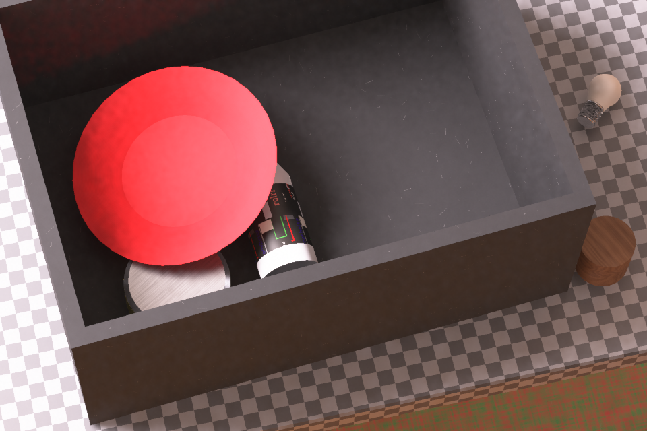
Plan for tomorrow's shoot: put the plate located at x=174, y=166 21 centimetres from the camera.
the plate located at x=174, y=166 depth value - 170 centimetres.
